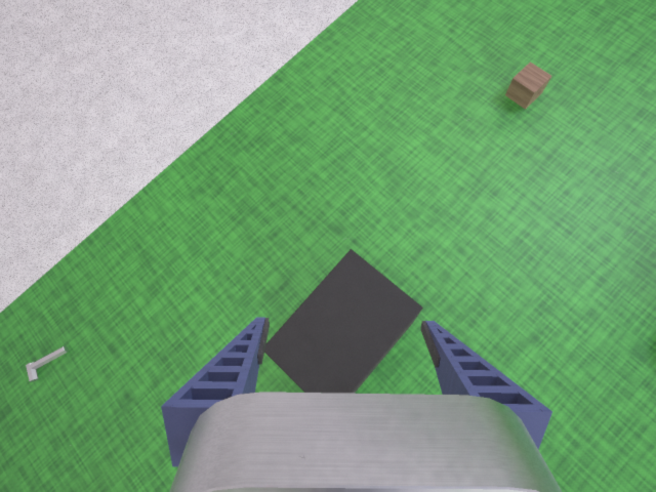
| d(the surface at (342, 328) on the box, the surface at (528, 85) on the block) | 281 millimeters |
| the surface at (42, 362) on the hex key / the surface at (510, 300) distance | 413 millimeters |
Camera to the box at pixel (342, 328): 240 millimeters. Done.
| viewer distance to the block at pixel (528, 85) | 348 millimeters |
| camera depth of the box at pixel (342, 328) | 240 millimeters |
